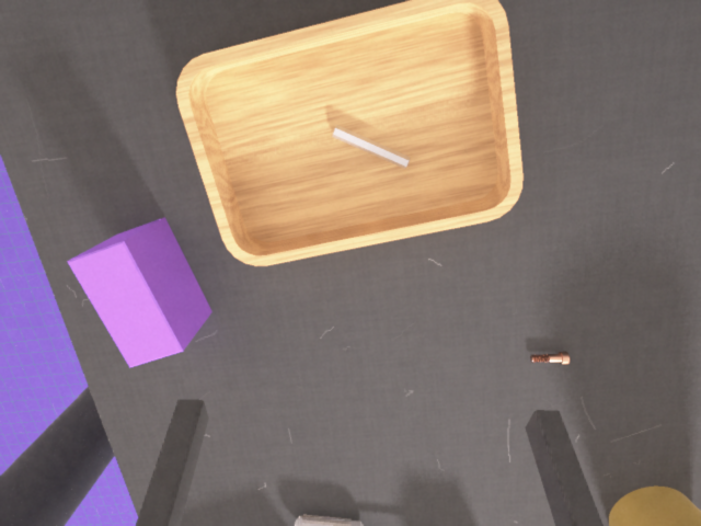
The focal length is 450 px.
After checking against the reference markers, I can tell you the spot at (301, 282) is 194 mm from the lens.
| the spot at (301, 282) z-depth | 194 mm |
